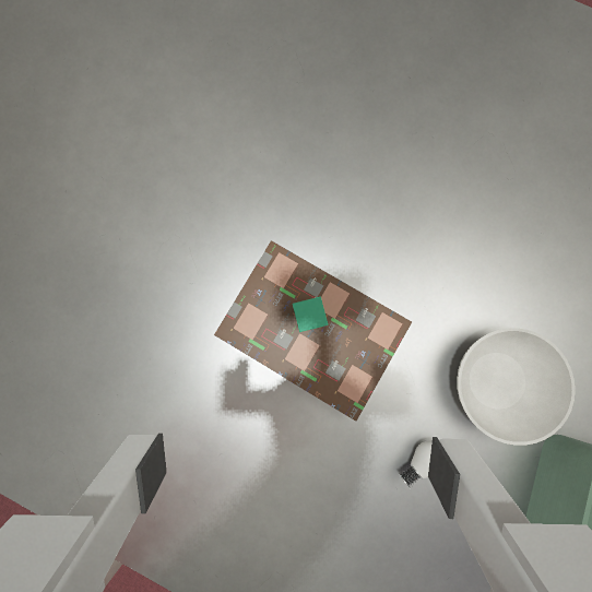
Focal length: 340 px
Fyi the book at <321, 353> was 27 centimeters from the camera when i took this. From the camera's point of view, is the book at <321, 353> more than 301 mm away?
No
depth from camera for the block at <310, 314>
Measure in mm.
251 mm
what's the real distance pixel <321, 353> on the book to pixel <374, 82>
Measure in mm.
251 mm
